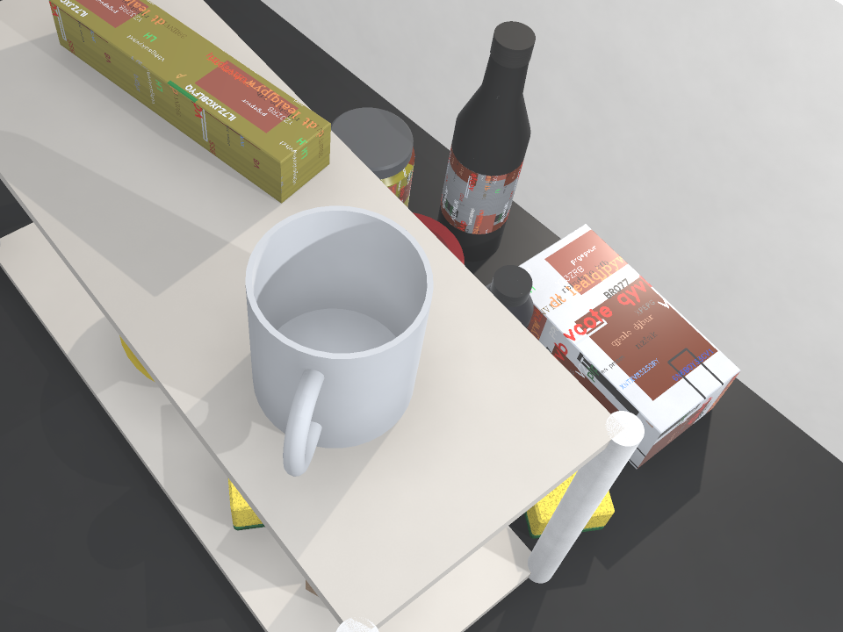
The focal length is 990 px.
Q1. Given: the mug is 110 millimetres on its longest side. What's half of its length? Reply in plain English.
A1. That comes to 55 millimetres.

